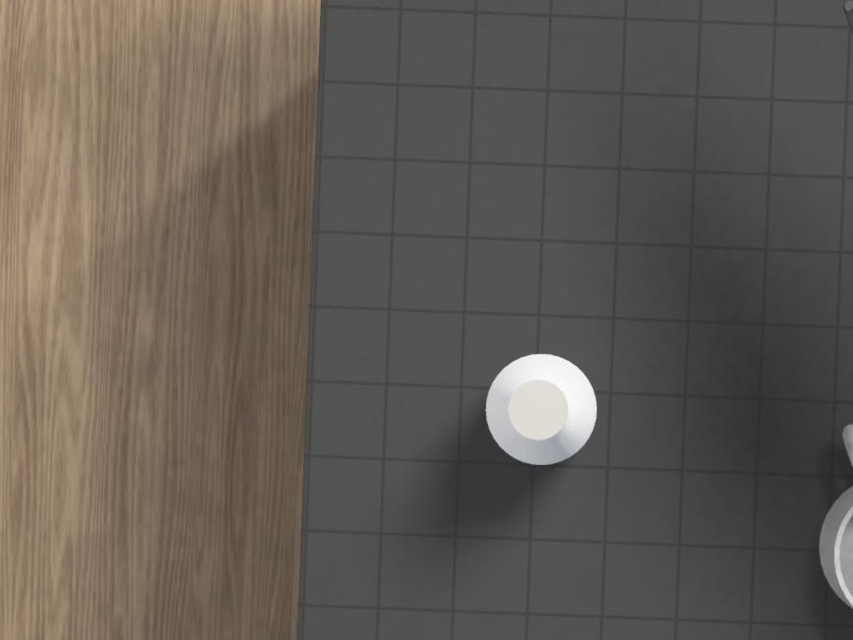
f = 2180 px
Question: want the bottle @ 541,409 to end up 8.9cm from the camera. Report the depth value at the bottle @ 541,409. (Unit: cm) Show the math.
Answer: True size ≈ 5.9 cm
Edges: (486, 409), (596, 409)
Apparent size = 596 - 486 = 110 px
Depth = focal length * true size / apparent size = 2180 * 5.9 / 110 = 116.9 cm
